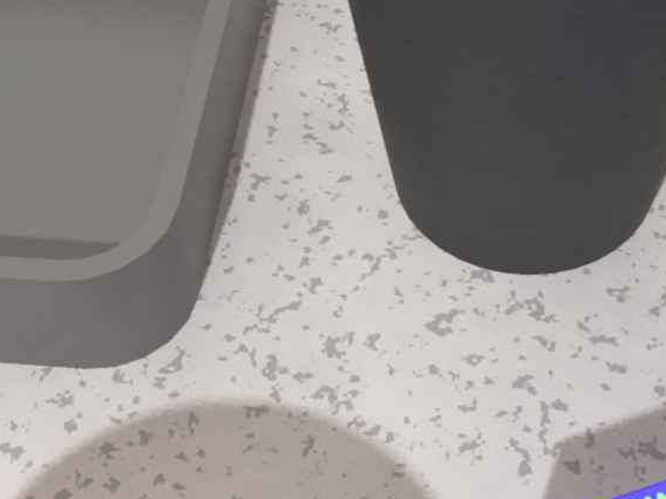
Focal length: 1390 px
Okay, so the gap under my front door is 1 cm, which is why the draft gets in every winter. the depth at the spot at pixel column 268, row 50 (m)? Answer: 0.367 m.
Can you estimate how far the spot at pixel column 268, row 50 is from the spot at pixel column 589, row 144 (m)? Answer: 0.121 m.
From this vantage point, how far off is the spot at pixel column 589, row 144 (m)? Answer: 0.272 m.
